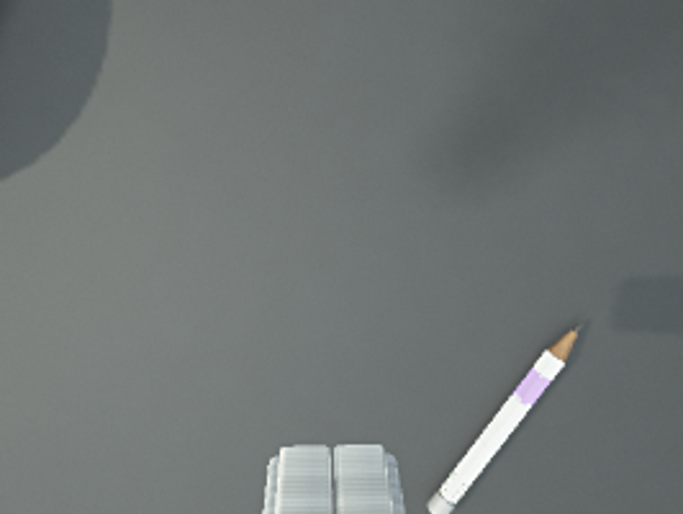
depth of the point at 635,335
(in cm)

21.2

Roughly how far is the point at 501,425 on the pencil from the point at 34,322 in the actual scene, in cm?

17.9

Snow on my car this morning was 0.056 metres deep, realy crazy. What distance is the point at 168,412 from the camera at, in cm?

22.4

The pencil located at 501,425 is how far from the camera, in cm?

21.5

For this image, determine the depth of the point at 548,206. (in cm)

20

